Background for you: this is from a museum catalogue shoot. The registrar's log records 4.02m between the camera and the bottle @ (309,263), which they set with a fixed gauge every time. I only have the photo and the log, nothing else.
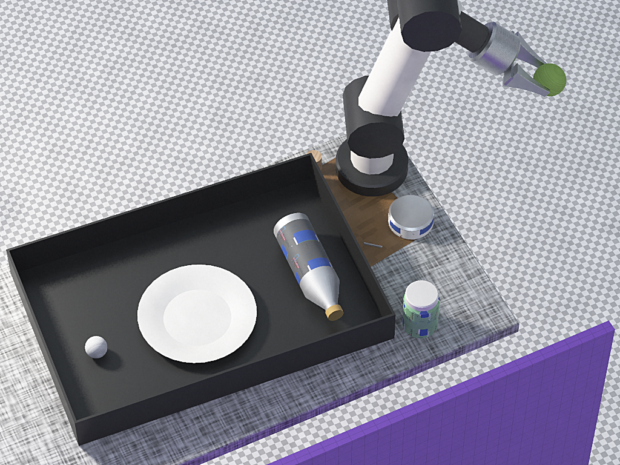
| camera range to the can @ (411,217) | 4.13m |
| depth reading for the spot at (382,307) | 4m |
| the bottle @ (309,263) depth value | 4.02m |
